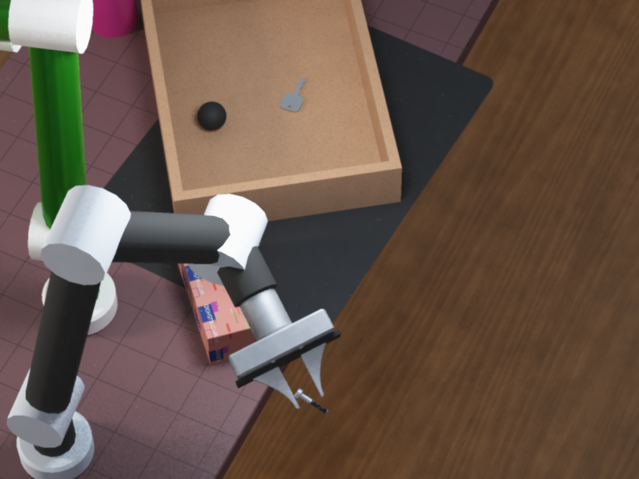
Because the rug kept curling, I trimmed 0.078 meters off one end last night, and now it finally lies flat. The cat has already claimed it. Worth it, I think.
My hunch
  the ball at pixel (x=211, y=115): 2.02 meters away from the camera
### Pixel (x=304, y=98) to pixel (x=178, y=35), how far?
0.21 meters.

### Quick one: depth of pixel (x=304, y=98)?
2.83 meters.

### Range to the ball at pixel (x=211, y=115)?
2.77 meters.

